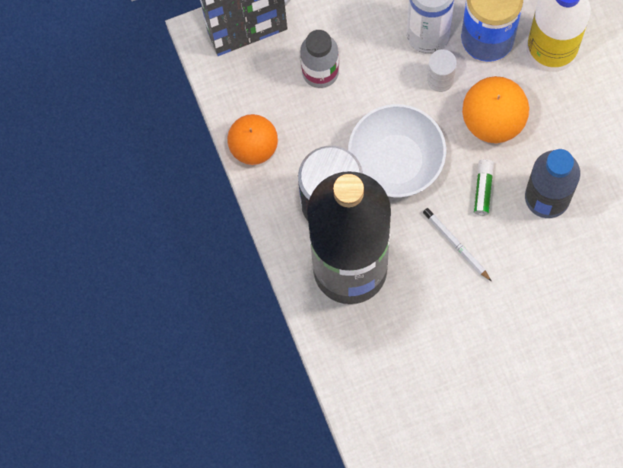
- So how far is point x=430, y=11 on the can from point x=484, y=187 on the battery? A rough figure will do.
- 0.2 m
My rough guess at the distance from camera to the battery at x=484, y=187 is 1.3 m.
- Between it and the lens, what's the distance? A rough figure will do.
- 2 m
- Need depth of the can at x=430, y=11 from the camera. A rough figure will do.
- 1.9 m
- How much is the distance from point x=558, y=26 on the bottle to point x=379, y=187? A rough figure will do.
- 0.3 m
